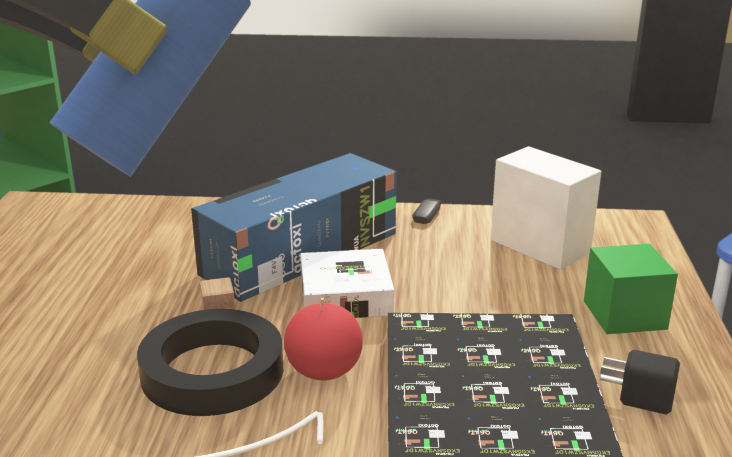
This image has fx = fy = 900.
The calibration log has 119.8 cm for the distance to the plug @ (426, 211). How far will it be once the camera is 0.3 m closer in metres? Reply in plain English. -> Going by the figure you gave, it's 0.898 m.
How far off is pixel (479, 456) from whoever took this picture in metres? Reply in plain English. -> The depth at pixel (479, 456) is 0.754 m.
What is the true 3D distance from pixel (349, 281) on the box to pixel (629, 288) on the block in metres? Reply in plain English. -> Straight-line distance, pixel (349, 281) on the box to pixel (629, 288) on the block: 0.297 m.
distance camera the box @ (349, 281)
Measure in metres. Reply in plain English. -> The depth at the box @ (349, 281) is 0.989 m.
